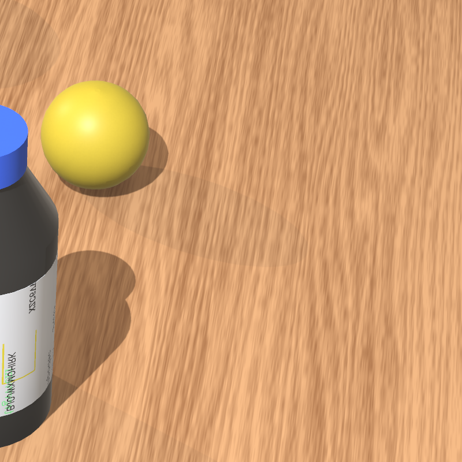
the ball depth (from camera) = 799mm.
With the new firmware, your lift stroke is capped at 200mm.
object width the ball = 42mm.
